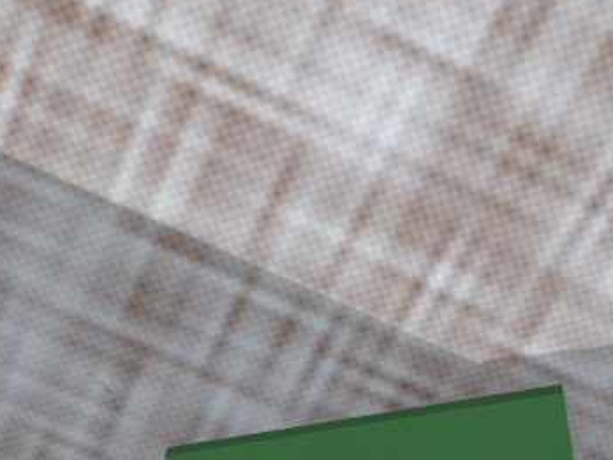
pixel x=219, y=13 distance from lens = 12.3 cm
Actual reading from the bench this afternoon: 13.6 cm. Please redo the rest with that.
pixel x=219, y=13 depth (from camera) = 13.6 cm
